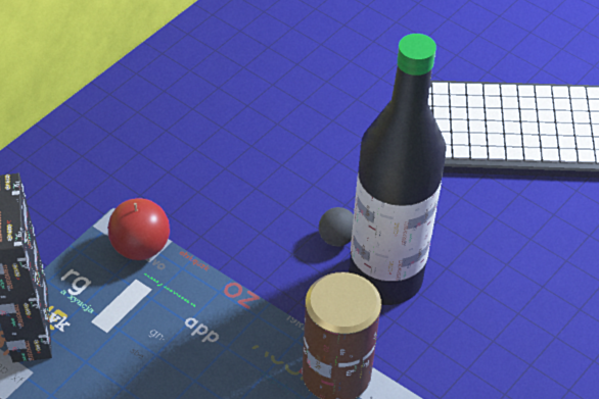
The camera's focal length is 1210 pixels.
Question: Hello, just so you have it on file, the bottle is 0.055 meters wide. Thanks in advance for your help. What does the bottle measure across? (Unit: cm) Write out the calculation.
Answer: Real size = 5.5 cm (given)
There's nothing to calculate: the width is 5.5 cm.
